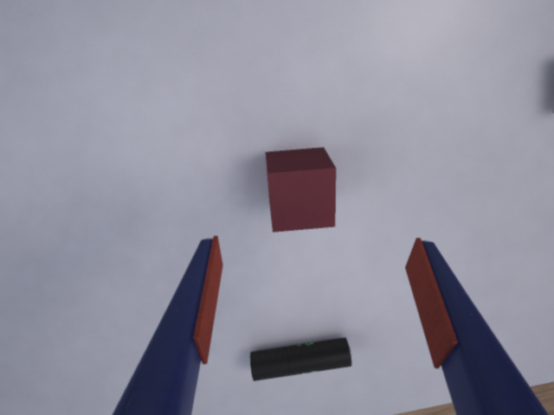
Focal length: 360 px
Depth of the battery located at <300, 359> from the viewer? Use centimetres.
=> 23.3 centimeters
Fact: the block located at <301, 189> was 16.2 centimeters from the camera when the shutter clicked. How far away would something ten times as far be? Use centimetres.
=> 162 centimeters
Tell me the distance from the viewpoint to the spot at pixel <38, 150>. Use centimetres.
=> 17.6 centimeters
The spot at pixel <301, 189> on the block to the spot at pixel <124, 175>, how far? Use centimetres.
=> 9.2 centimeters
